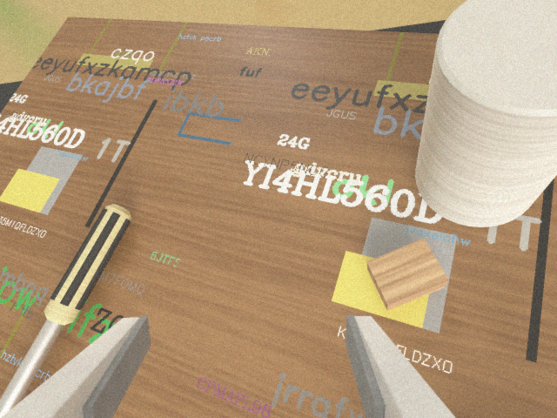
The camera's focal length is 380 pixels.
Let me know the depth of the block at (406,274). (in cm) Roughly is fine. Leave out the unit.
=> 17
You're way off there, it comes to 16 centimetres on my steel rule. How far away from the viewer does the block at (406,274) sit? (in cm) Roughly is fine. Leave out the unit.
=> 16
